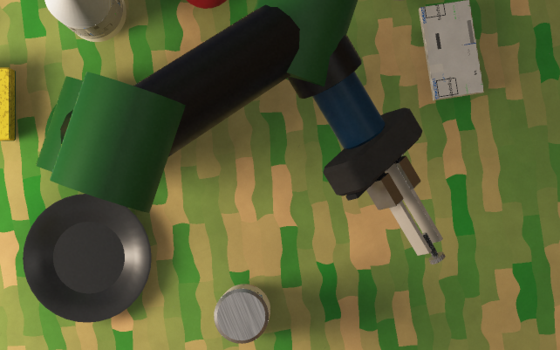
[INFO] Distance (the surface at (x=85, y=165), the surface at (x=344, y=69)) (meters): 0.3
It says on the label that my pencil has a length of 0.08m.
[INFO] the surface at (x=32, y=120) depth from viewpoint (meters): 2
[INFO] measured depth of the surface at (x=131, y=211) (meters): 2
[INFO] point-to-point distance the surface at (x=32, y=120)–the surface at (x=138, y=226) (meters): 0.2
